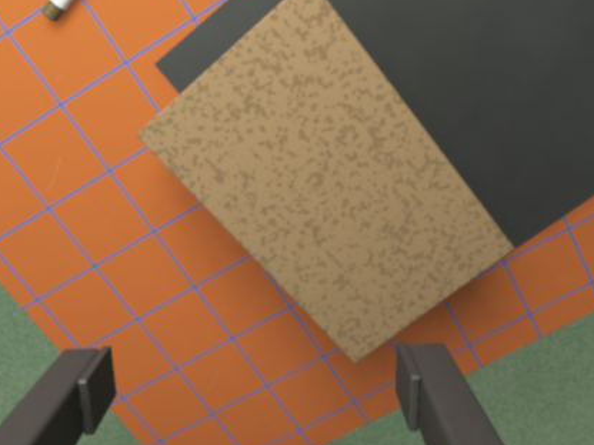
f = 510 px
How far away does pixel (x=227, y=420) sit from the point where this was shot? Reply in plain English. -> 43 cm.
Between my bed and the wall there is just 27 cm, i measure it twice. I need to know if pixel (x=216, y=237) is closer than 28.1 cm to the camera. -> no
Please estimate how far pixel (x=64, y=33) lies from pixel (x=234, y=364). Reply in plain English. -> Approximately 27.1 cm.
